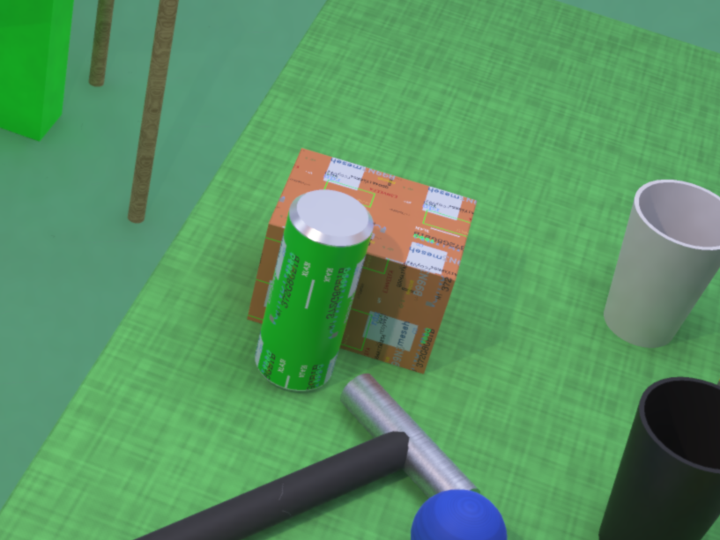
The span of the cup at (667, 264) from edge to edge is 6.7 cm.
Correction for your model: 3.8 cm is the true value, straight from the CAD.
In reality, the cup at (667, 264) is 3.8 cm wide.
